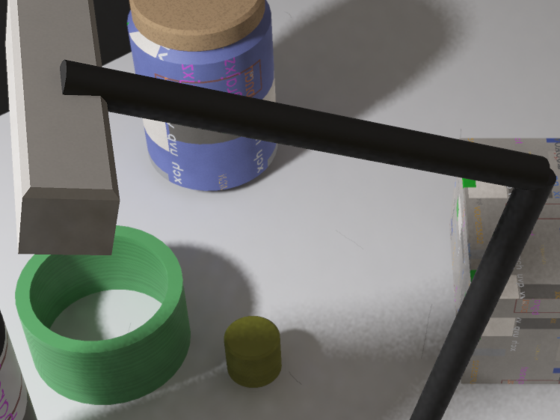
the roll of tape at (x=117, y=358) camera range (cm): 65
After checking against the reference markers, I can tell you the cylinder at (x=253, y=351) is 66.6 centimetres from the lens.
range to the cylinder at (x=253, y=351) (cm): 66.6
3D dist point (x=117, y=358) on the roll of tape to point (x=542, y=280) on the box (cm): 22.7
